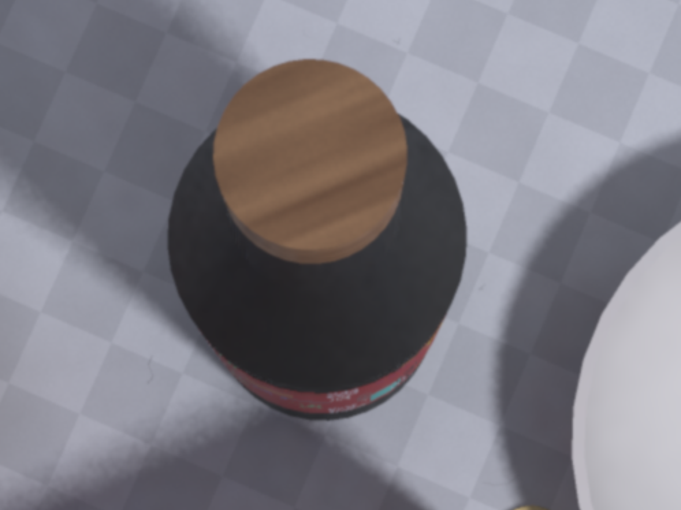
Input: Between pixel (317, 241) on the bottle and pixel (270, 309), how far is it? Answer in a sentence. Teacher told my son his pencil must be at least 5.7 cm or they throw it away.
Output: The segment joining pixel (317, 241) on the bottle and pixel (270, 309) has a length of 6.5 cm.
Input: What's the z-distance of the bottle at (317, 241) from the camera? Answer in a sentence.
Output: Relative to the camera, the bottle at (317, 241) sits at a depth of 31.6 cm.
